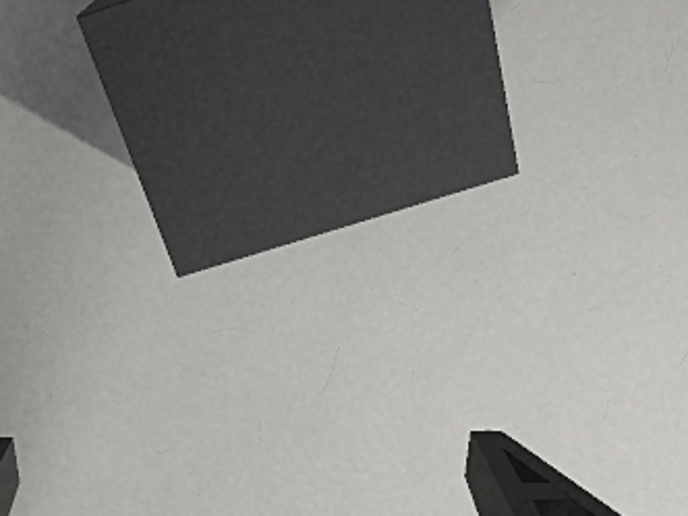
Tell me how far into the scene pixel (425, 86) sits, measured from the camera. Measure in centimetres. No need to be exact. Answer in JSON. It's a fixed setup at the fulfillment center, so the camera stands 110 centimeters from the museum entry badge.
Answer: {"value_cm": 27}
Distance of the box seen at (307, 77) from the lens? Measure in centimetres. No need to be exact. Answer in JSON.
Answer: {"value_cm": 26}
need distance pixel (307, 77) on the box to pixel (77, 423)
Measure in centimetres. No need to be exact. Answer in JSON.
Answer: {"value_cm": 24}
